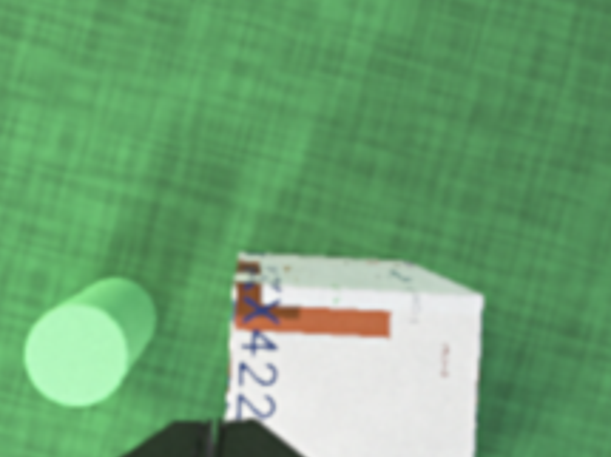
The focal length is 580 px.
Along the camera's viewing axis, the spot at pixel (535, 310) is 306 mm out.
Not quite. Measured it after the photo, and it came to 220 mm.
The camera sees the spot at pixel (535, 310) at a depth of 220 mm.
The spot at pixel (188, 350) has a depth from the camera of 208 mm.
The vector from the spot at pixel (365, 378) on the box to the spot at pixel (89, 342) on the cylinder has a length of 76 mm.
